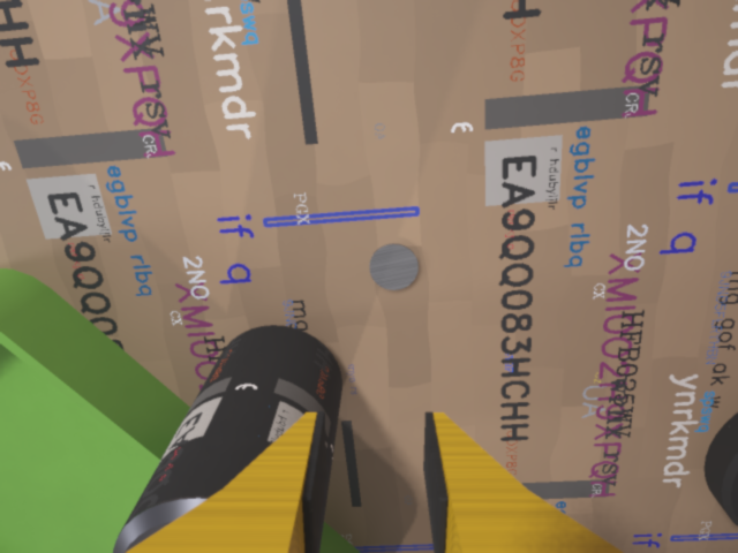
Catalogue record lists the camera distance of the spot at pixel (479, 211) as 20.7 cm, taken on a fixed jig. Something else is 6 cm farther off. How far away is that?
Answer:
26.7 cm.
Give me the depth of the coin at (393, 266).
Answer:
21.5 cm.
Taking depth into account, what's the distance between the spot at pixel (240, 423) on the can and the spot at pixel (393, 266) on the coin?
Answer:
8.6 cm.
